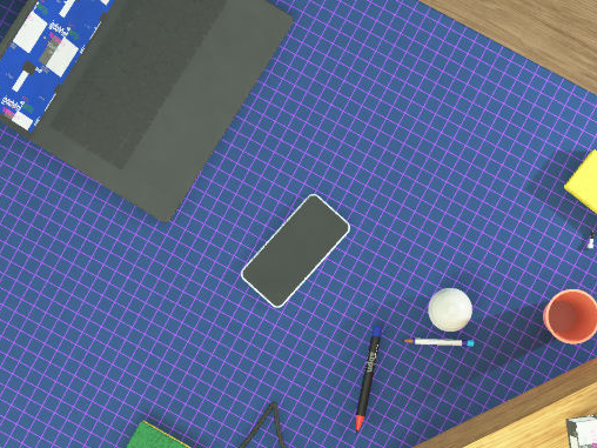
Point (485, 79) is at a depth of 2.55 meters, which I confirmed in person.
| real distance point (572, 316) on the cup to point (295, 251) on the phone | 0.37 meters |
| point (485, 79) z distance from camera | 2.55 meters |
